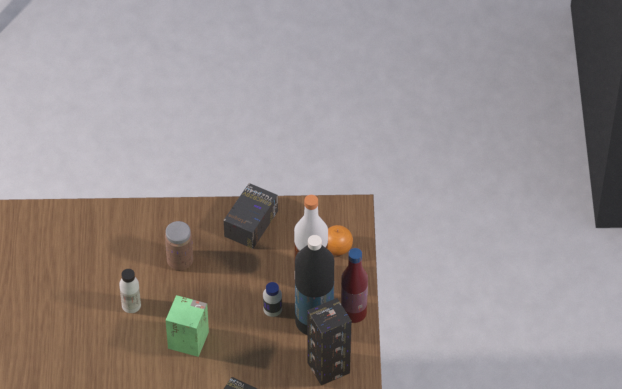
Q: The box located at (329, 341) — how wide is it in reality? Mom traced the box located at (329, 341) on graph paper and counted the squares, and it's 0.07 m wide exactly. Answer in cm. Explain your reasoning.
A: Physical size ≈ 7.0 cm (your figure)
So the width is 7.0 cm.
